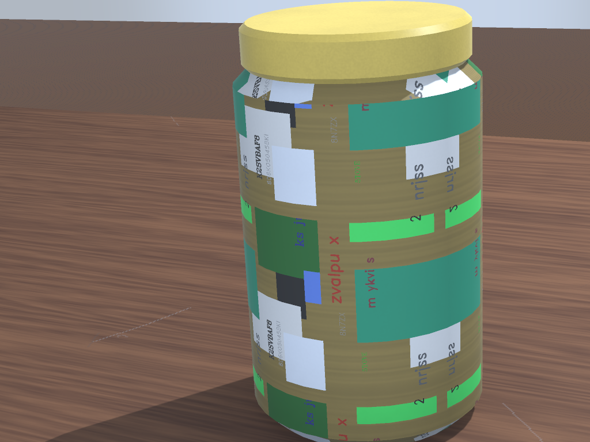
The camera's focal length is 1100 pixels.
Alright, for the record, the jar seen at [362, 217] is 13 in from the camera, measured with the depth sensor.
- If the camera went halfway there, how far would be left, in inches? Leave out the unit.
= 6.5
